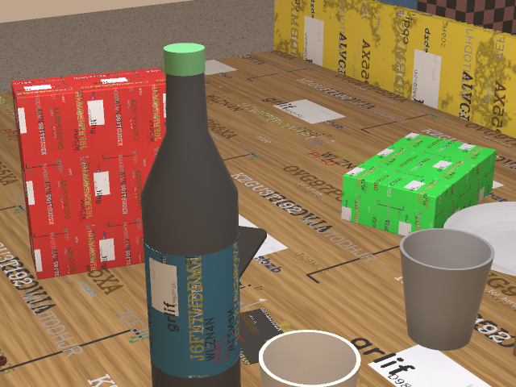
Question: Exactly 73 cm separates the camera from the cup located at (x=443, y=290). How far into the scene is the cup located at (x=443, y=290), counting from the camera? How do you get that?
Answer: Distance = 73.0 cm (given)
There's nothing to calculate: the depth is 73.0 cm.
